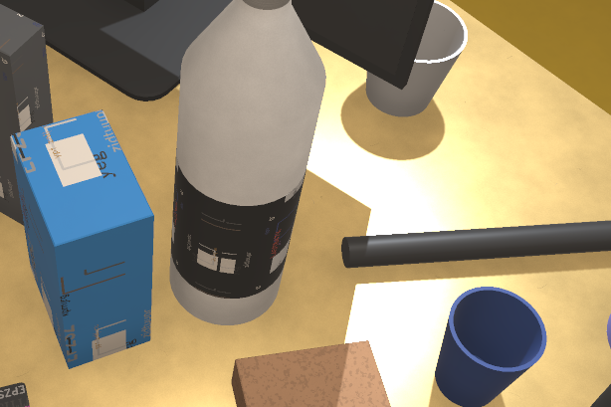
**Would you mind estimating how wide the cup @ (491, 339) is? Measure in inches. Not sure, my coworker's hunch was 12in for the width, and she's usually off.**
2.5

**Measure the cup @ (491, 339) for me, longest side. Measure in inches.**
3.4

